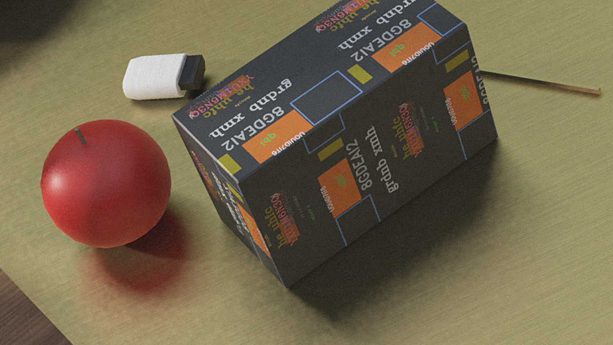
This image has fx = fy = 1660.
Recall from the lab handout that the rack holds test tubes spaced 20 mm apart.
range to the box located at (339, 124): 730 mm
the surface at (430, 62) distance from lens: 741 mm
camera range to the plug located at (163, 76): 871 mm
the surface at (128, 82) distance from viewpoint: 876 mm
